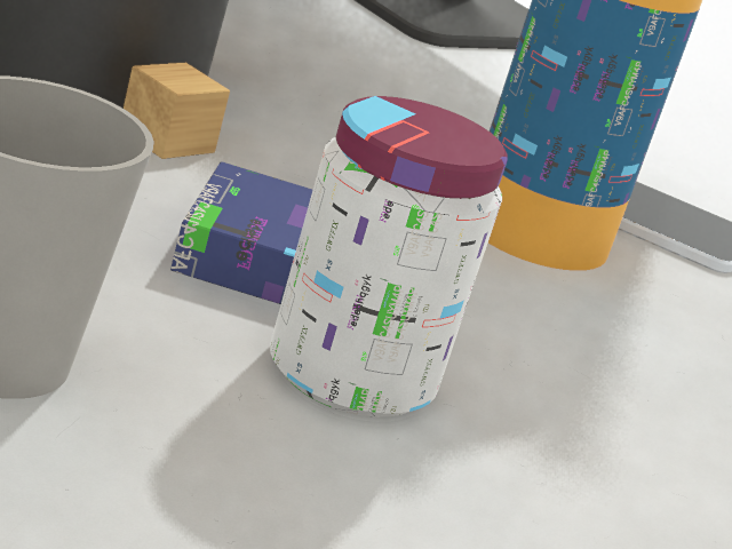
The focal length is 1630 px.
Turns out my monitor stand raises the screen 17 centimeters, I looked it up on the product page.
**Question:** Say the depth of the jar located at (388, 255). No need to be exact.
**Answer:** 67 centimeters.

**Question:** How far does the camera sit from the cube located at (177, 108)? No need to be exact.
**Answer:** 89 centimeters.

